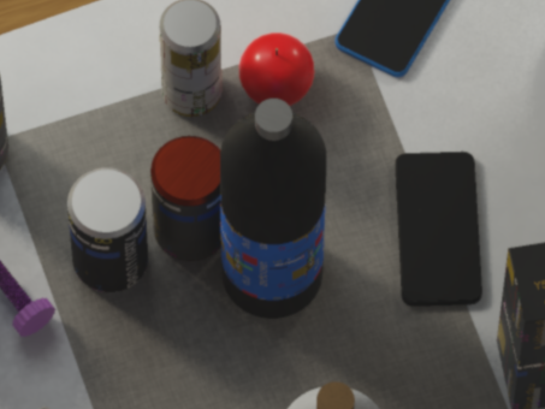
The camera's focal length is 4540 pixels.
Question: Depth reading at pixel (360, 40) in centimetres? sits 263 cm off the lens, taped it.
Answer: 263 centimeters

